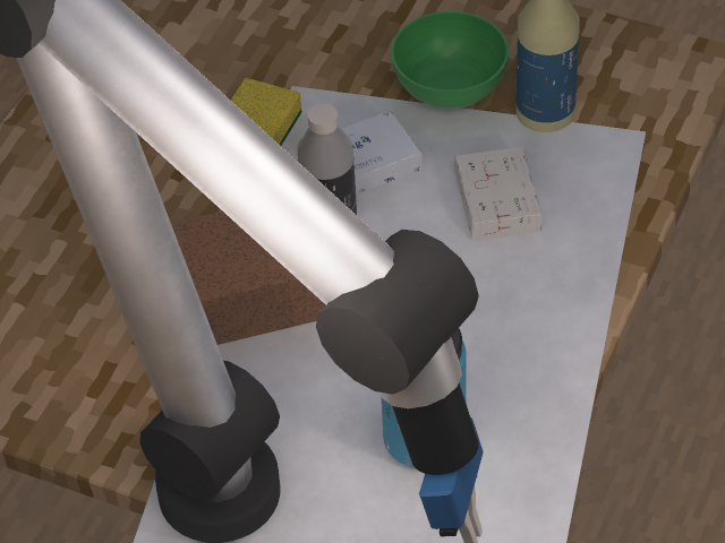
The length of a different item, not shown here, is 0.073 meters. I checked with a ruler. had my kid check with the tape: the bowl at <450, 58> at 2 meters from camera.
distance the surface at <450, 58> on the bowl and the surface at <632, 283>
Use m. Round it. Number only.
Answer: 0.3
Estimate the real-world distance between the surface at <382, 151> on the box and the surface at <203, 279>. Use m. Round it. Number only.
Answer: 0.2
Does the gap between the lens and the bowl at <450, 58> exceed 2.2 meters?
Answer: Nope
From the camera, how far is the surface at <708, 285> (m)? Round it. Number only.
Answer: 2.7
